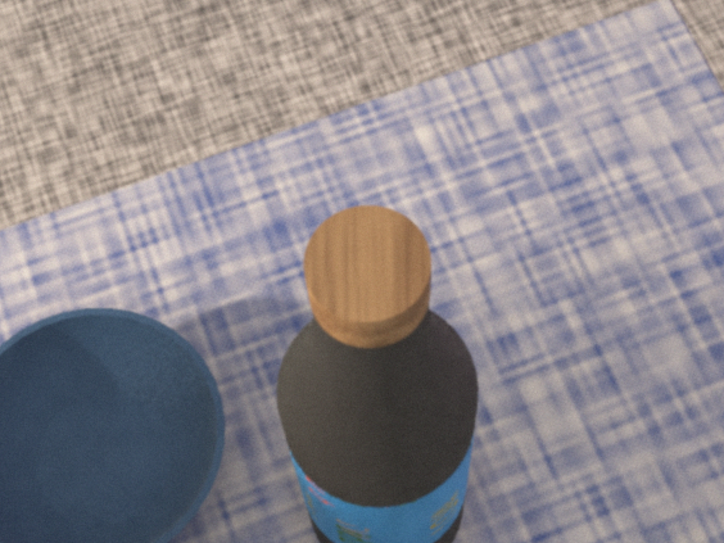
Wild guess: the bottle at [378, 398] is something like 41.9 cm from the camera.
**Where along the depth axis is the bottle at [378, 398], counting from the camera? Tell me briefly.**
Around 36.3 cm.

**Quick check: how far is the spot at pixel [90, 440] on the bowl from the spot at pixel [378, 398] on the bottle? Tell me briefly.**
Roughly 21.4 cm.

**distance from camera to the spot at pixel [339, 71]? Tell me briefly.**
Roughly 159 cm.

